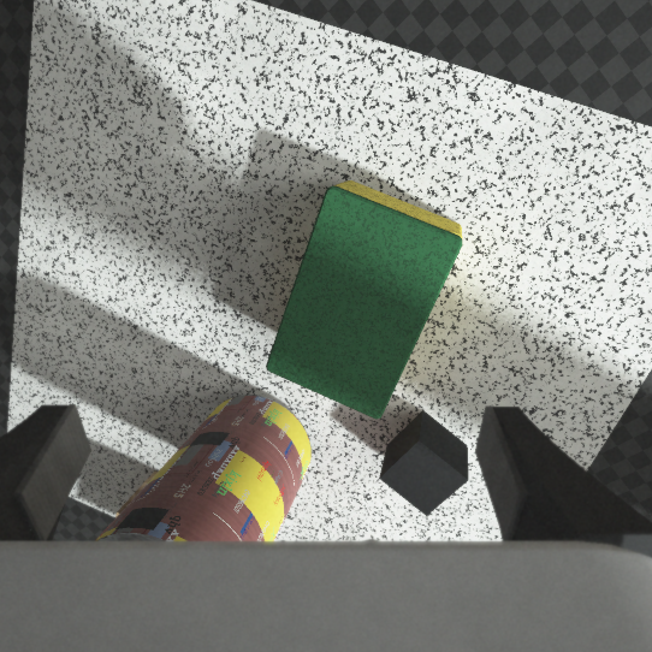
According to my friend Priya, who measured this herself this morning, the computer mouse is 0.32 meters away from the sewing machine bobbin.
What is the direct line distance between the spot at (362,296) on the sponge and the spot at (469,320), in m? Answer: 0.066 meters
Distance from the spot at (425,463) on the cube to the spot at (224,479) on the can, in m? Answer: 0.096 meters
